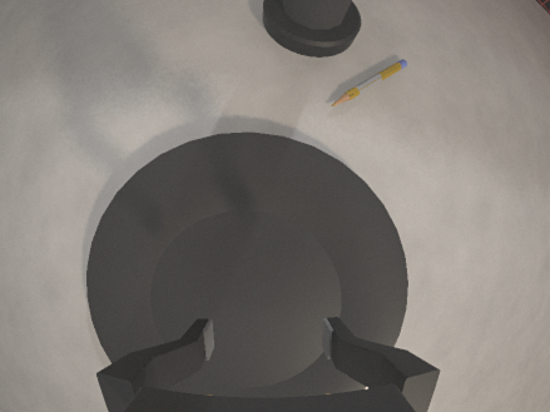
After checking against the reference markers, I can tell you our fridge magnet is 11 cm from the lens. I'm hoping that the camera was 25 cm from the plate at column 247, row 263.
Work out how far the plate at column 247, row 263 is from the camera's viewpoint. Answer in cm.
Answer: Roughly 19 cm from the viewpoint.
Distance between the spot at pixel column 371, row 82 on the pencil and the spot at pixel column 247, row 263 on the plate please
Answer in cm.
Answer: Looks like 18.1 cm.
